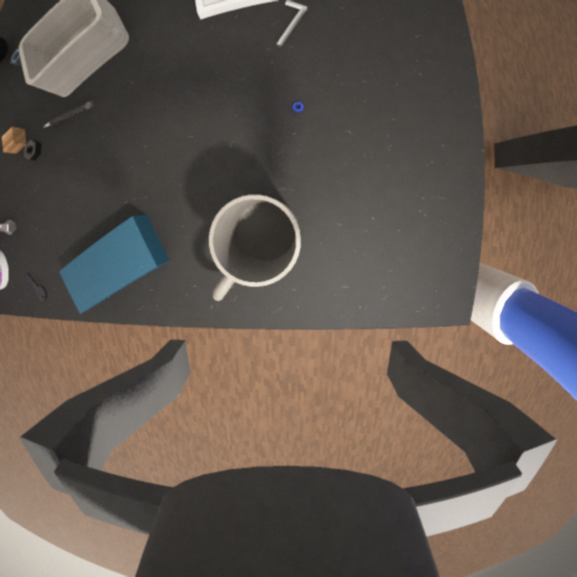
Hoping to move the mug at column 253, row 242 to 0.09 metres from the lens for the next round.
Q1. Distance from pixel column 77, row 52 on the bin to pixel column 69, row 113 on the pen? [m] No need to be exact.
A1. Around 0.09 metres

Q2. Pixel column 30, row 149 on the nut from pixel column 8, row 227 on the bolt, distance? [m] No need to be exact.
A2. Around 0.12 metres

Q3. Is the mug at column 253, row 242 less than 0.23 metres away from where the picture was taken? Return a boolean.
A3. False

